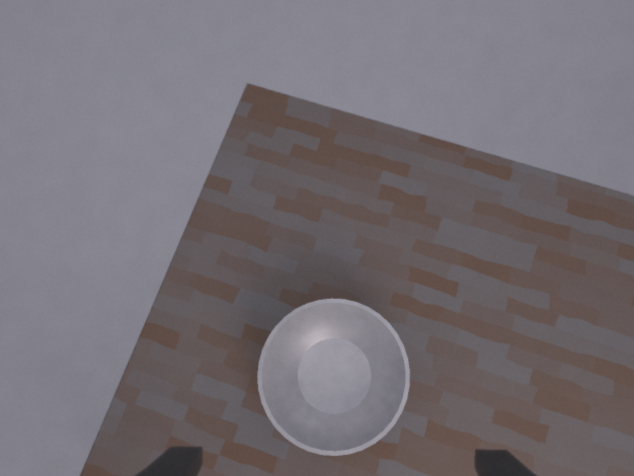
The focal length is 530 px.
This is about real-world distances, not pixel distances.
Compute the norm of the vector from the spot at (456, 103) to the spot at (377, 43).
26 cm

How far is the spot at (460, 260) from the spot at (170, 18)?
125.3 cm

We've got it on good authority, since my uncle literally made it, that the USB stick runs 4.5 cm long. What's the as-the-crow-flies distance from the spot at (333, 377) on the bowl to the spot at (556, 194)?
23.8 cm

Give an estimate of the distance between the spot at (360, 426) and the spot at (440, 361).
8 cm

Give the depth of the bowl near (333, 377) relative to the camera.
40.5 cm

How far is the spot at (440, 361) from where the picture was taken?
40.8 cm

